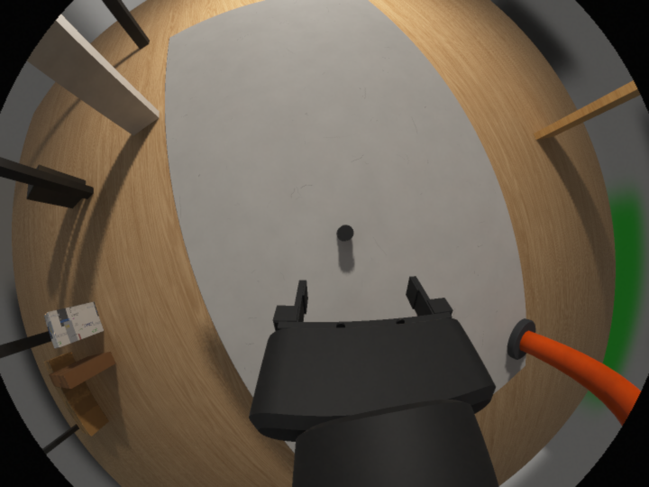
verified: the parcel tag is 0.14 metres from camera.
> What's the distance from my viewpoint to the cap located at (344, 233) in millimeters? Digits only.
271
